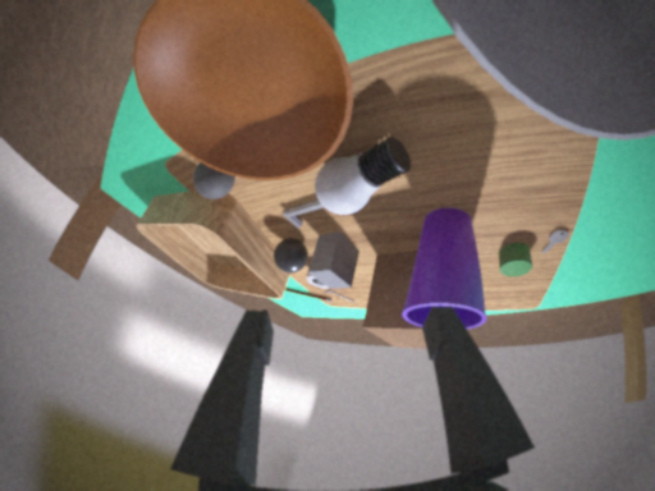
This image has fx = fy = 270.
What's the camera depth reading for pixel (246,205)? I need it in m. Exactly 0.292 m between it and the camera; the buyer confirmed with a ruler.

0.292 m

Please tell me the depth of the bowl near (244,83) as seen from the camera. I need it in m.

Roughly 0.154 m

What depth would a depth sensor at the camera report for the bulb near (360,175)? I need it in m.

Roughly 0.169 m

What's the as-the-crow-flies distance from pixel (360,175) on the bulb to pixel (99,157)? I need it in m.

Roughly 2.647 m

